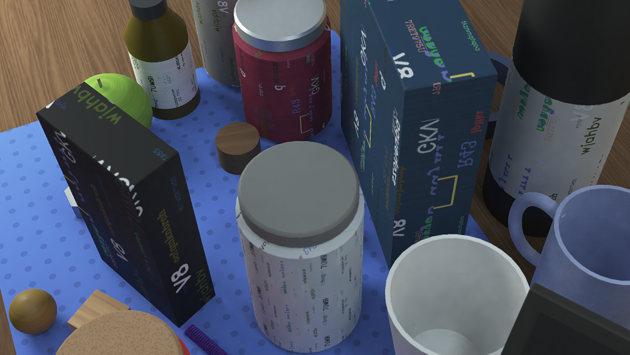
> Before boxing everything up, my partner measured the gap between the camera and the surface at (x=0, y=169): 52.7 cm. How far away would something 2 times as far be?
105.4 cm
